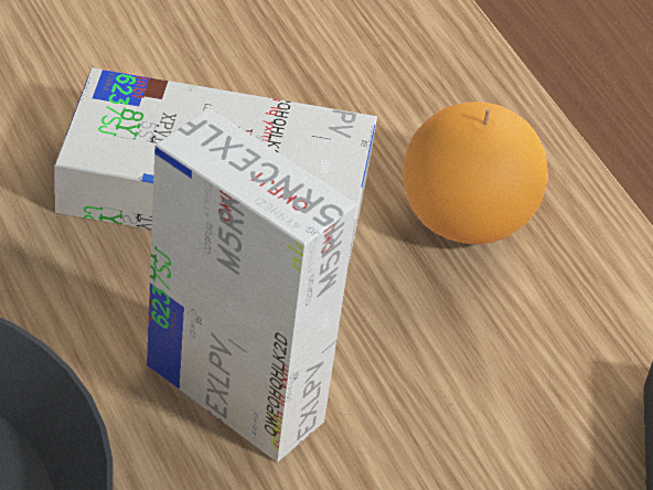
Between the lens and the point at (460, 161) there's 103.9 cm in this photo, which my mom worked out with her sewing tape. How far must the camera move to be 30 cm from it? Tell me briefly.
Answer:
That comes to 73.9 cm.
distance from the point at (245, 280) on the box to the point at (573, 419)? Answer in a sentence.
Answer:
The point at (245, 280) on the box and the point at (573, 419) are 21.6 cm apart.
